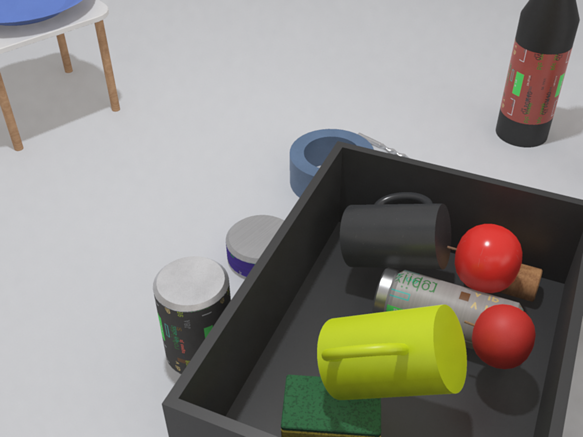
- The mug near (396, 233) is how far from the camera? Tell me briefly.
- 75.7 centimeters or so.
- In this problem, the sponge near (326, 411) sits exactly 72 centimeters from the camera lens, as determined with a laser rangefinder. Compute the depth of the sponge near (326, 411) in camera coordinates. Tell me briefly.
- According to the information above, 72 centimeters.
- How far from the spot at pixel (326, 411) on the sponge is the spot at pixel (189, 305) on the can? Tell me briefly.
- 17.5 centimeters
